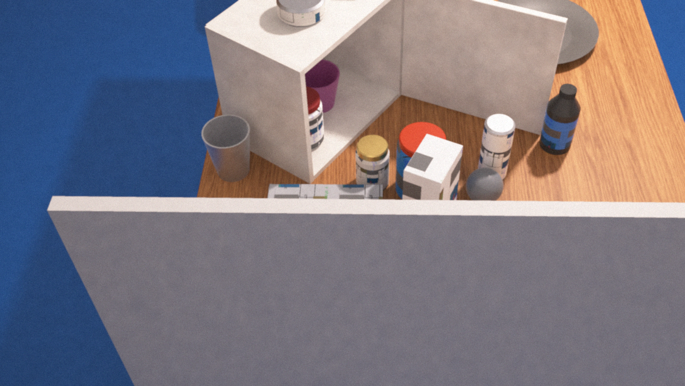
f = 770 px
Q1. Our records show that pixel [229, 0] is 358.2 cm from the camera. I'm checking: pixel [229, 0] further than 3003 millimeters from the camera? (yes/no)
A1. Yes

